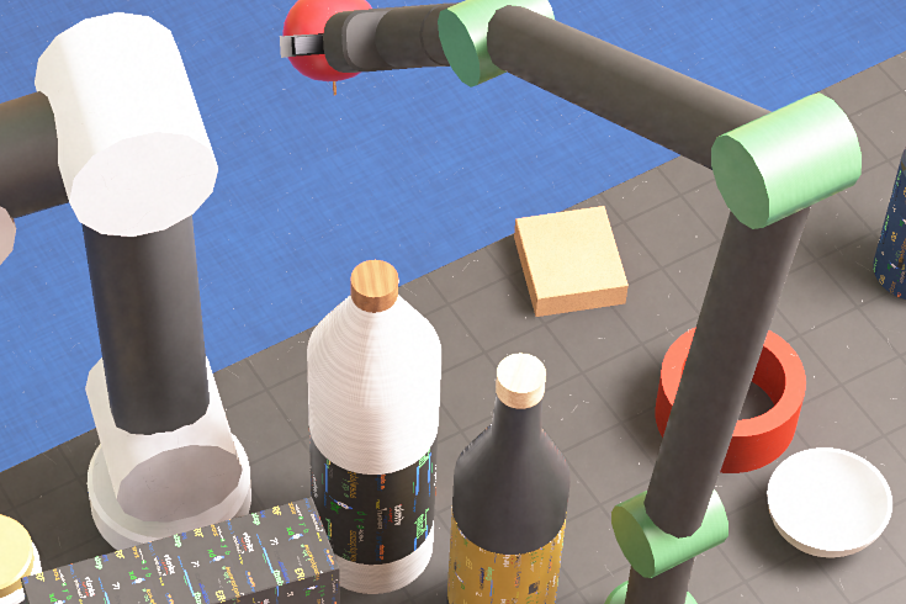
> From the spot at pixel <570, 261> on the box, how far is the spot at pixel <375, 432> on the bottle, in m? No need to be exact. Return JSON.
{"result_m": 0.4}
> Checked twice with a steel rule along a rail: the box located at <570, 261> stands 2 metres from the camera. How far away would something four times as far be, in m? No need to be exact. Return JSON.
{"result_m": 8}
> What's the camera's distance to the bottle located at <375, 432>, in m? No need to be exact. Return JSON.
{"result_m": 1.7}
